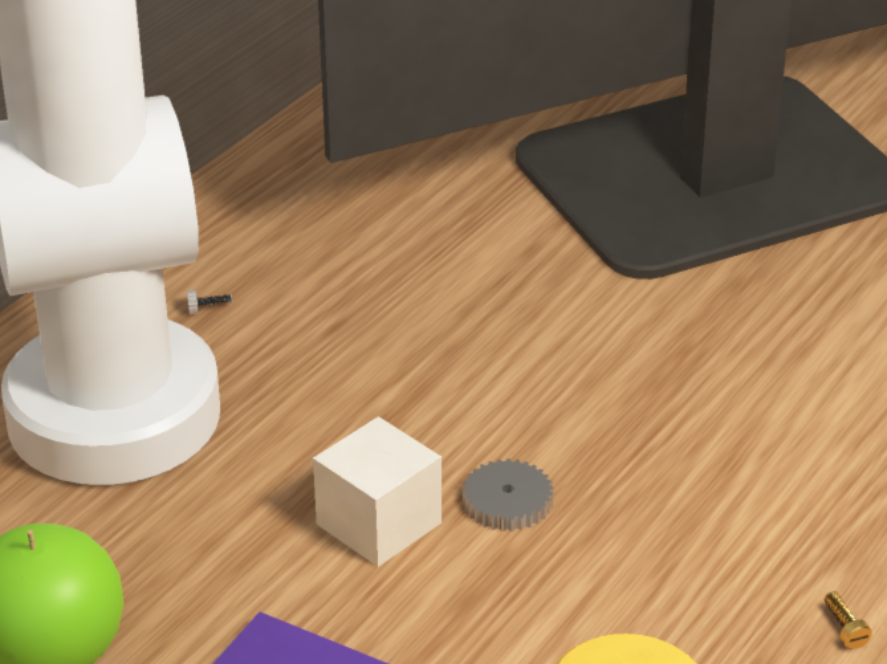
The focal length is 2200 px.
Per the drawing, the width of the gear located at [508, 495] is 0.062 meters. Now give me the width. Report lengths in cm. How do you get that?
Physical size ≈ 6.2 cm (given)
So the width is 6.2 cm.
